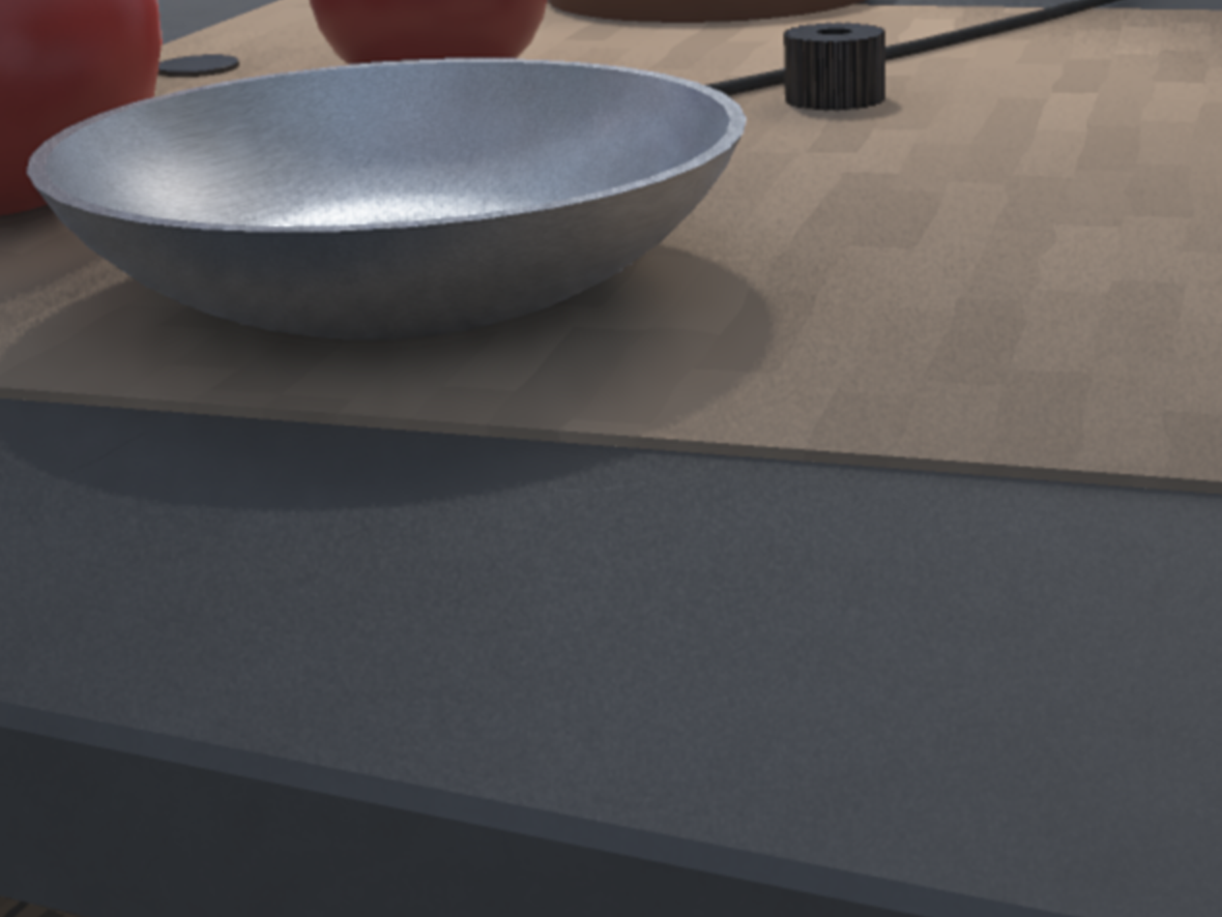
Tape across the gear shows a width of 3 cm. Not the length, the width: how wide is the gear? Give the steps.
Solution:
Real size = 3.0 cm (given)
So the width is 3.0 cm.
